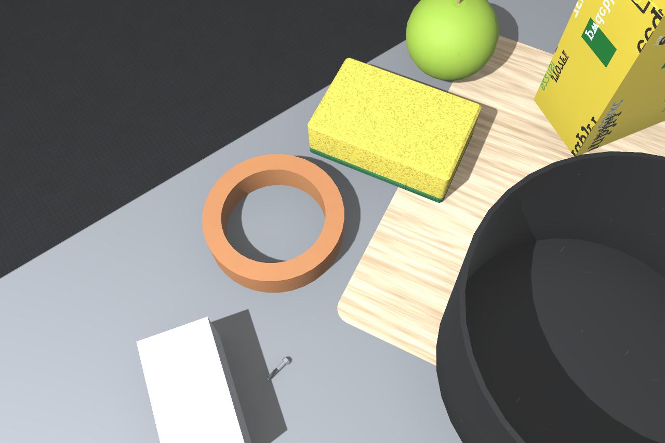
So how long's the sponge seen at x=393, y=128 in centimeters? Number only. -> 11.5
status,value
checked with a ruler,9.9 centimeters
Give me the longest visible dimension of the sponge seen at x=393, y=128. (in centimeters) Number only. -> 9.9
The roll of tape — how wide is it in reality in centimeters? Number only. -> 8.8
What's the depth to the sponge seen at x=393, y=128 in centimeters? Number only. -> 40.2
